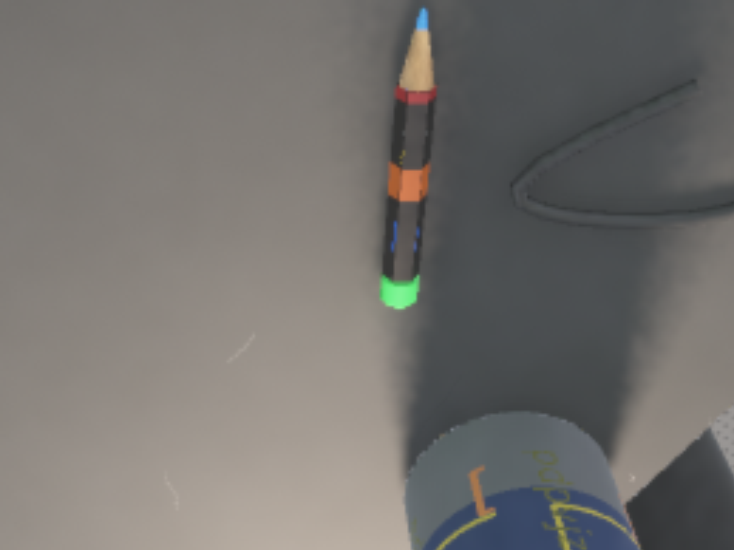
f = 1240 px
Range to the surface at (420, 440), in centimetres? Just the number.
39.3
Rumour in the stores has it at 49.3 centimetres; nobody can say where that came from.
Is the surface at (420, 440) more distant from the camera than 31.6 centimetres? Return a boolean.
True
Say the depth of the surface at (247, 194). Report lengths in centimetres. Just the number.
34.2
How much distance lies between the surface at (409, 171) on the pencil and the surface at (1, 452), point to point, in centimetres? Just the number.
16
